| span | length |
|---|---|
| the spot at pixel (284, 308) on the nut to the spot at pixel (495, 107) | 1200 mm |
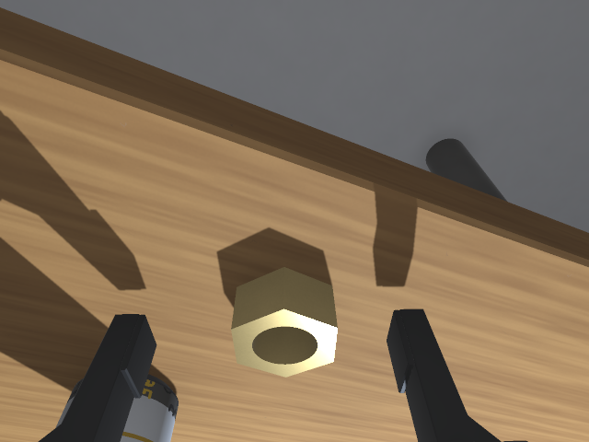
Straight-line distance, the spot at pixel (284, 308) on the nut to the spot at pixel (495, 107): 1200 mm.
